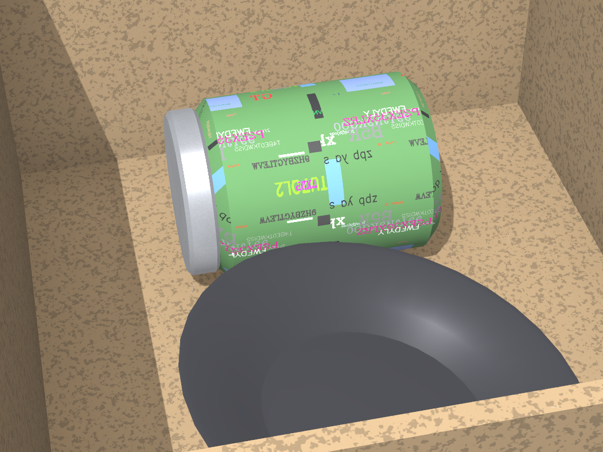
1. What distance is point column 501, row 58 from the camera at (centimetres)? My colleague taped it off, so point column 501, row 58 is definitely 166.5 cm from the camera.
166.5
